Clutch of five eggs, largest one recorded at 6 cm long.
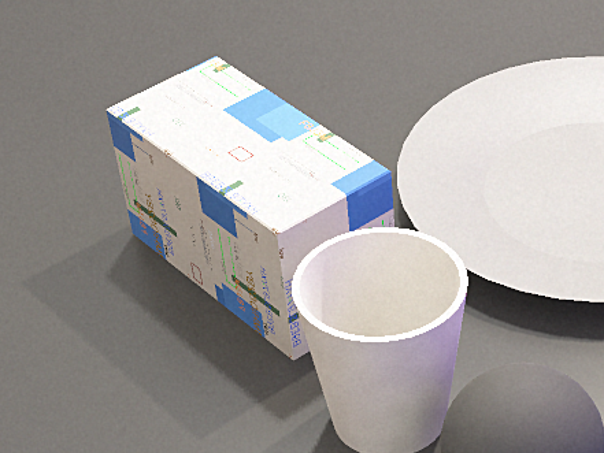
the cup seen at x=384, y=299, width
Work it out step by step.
Distance from the camera: about 64.1 cm
Opposite edges: (314, 363), (461, 317)
Size in pixels = sqrt((461 - 314)^2 + (363 - 317)^2) = 154 px
Focal length: about 1600 px
Physical size = distance from the camera * size in pixels / focal length = 64.1 * 154 / 1600 = 6.2 cm
